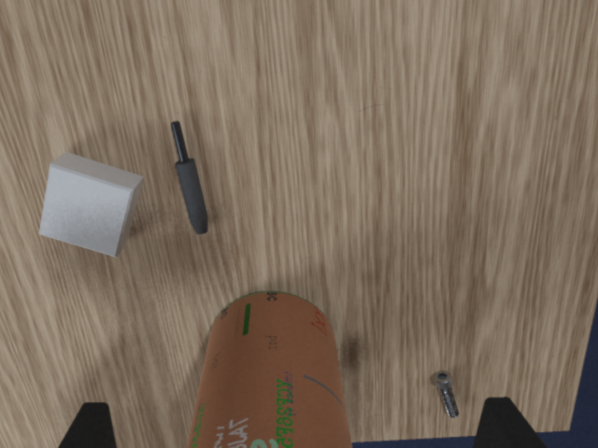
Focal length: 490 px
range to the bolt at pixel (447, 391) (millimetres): 273
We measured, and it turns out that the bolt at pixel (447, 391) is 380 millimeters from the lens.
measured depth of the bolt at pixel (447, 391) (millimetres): 380
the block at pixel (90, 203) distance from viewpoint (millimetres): 289
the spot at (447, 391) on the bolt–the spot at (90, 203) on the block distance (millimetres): 289
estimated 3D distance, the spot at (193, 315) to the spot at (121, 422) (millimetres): 126
